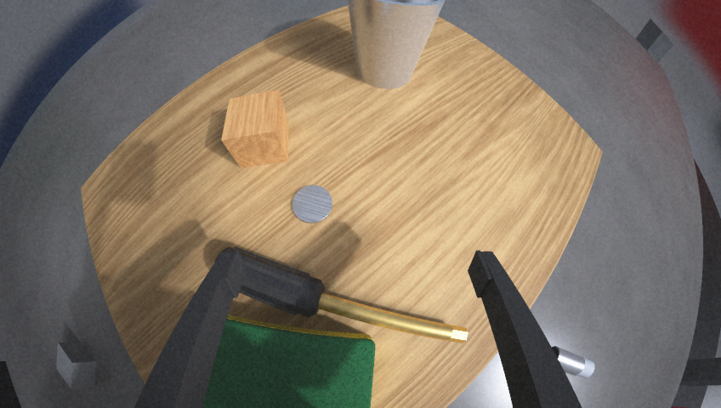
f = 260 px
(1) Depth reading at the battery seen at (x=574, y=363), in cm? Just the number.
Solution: 11.1
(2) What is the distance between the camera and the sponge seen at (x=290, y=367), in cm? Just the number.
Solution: 10.3
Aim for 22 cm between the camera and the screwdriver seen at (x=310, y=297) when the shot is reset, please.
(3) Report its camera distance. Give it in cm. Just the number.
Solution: 11.9
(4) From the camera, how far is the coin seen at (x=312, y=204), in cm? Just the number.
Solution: 15.8
